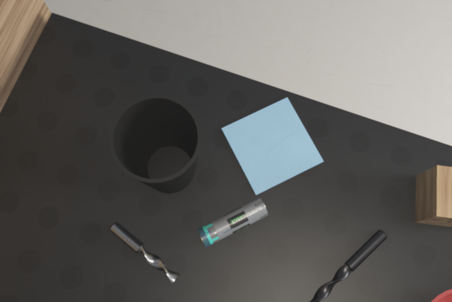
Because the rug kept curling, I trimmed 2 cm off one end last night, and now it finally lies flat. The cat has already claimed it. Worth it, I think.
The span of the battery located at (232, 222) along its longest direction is 6.5 cm.
